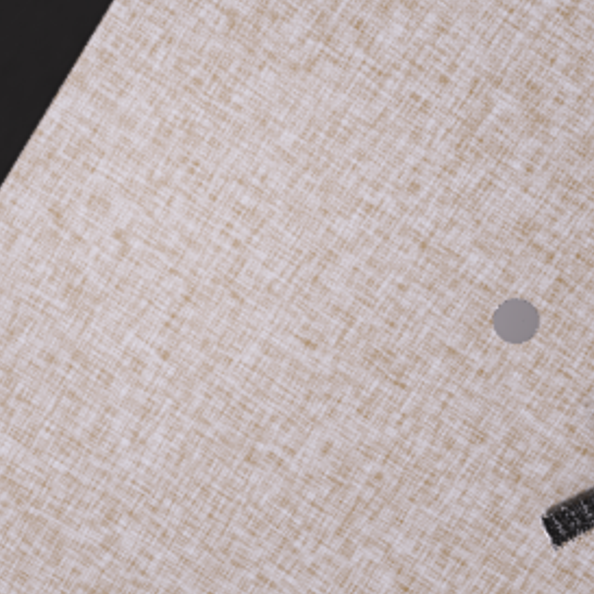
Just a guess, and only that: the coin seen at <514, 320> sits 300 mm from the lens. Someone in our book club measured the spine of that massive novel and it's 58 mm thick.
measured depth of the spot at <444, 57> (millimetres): 407
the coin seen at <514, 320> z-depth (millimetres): 413
